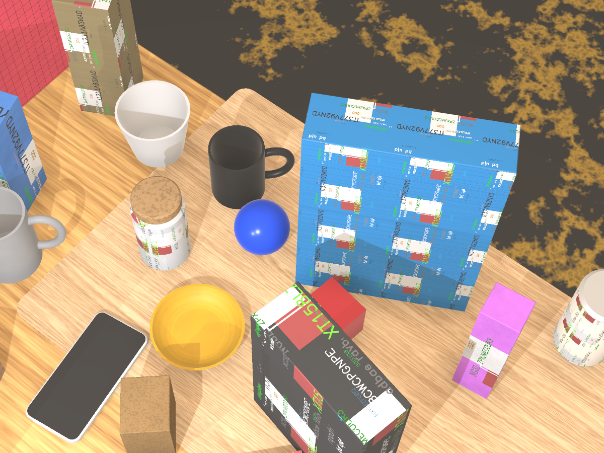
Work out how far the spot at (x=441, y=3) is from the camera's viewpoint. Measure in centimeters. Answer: About 227.5 centimeters
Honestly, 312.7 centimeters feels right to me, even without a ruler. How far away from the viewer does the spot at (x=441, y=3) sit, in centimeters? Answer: About 227.5 centimeters
